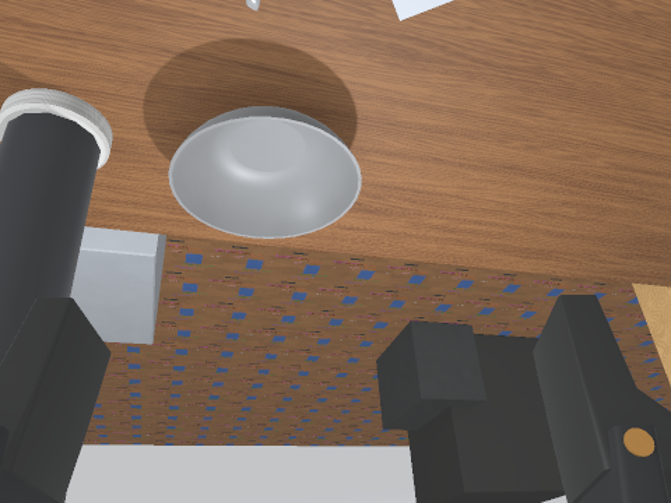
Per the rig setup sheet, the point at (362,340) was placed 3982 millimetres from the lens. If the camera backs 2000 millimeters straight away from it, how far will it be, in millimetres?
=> 5982 millimeters.
